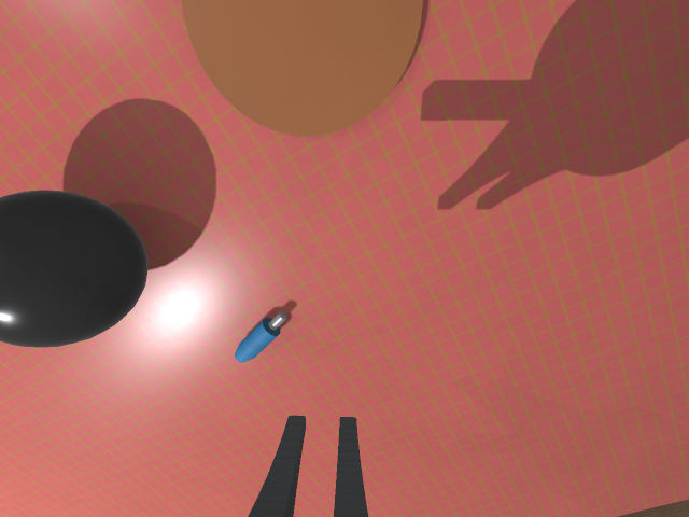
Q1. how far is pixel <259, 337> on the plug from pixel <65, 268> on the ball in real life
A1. ~9.2 centimeters.

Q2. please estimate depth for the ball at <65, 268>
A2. ~11.9 centimeters.

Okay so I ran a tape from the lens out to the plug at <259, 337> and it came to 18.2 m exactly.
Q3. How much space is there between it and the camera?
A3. I think there's been a mix-up: it looks like 18.2 centimeters, not 18.2 m.

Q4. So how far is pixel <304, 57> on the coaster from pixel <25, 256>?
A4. ~12.6 centimeters.

